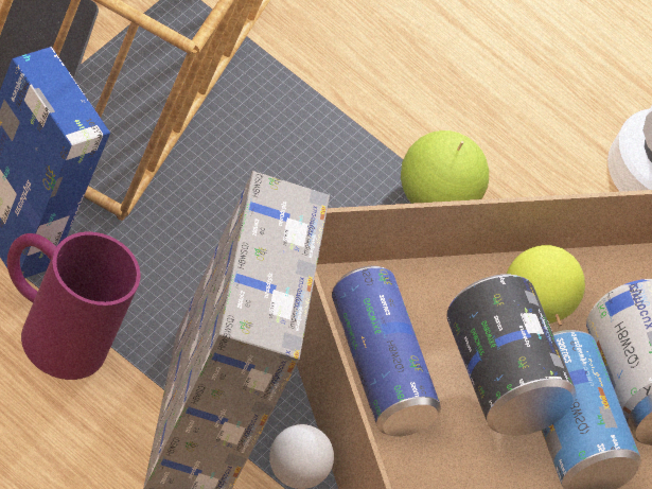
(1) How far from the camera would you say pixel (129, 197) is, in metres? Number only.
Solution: 2.95
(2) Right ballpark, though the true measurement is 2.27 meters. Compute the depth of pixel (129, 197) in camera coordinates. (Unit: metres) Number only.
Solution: 2.27
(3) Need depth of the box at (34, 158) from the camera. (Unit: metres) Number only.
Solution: 2.17
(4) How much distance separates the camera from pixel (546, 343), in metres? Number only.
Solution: 2.22
